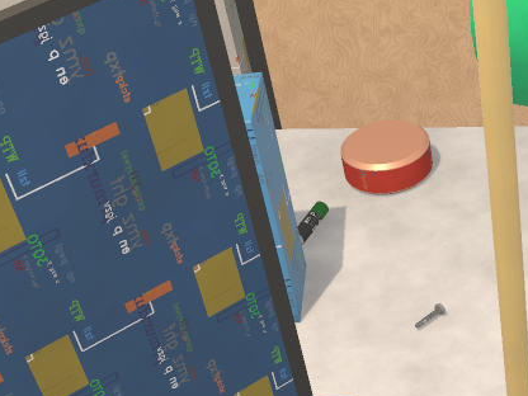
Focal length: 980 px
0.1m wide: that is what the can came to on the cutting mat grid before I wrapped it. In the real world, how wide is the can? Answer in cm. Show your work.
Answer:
Actual span ≈ 10.0 cm (as stated)
Answer: 10.0 cm
